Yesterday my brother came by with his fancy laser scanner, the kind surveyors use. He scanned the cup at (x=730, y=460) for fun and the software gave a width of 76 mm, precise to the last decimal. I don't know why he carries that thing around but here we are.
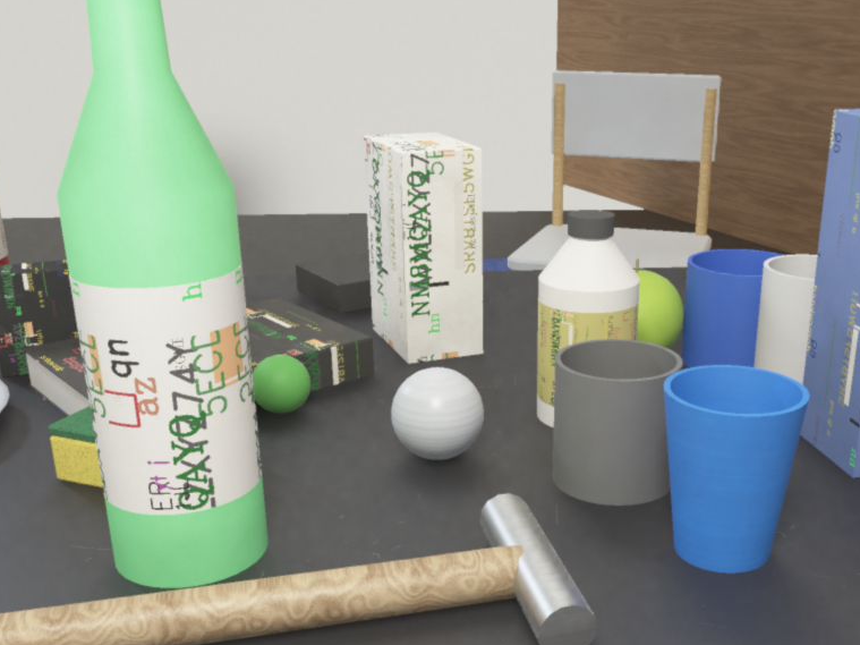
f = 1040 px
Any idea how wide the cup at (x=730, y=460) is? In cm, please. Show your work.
Actual span = 7.6 cm (as stated)
No estimate is needed, so the answer is 7.6 cm.
